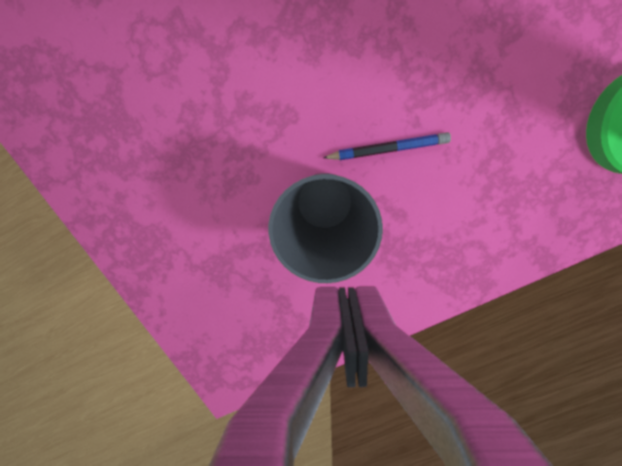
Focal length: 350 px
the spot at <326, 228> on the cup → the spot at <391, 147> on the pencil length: 93 mm
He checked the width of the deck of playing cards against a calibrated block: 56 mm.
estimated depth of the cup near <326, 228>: 324 mm
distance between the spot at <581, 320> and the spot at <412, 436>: 390 mm
